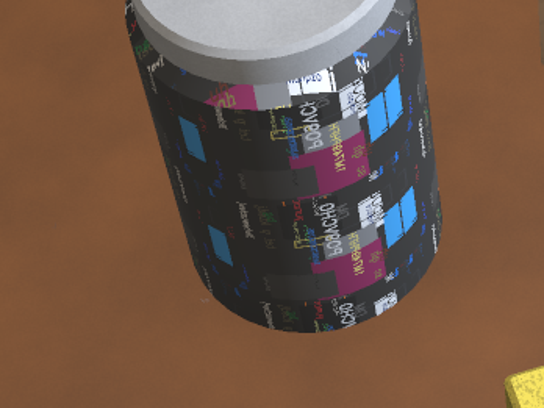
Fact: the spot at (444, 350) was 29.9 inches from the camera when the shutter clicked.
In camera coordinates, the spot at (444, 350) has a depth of 29.9 inches.
